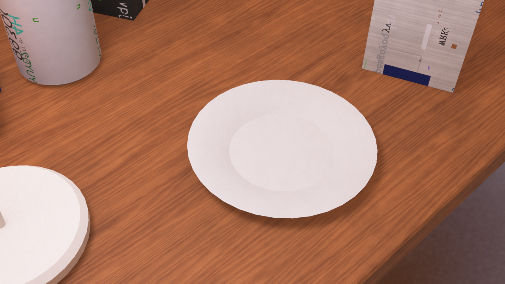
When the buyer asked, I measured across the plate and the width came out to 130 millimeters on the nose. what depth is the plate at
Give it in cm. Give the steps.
Real size ≈ 13.0 cm, as given
Edges: (188, 135), (376, 162)
Size in the image = sqrt((376 - 188)^2 + (162 - 135)^2) = 190 px
Focal length ≈ 620 px
Distance from the camera = focal length * real size / size in the image = 620 * 13.0 / 190 = 42.4 cm
